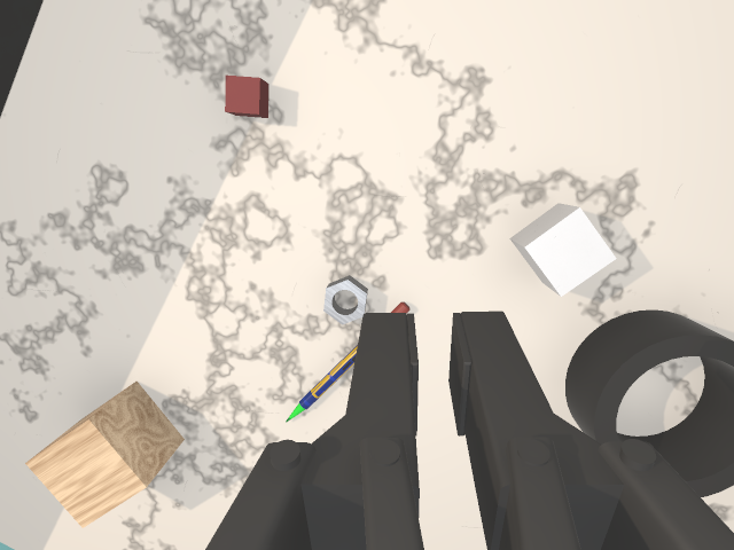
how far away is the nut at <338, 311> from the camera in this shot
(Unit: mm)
306 millimetres
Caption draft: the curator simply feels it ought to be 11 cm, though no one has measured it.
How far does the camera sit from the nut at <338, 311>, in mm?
306 millimetres
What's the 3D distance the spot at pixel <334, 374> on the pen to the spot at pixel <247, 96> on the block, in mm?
178 millimetres
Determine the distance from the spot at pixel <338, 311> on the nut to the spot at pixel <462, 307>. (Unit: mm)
80 millimetres
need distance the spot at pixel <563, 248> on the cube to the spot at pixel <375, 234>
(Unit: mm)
111 millimetres
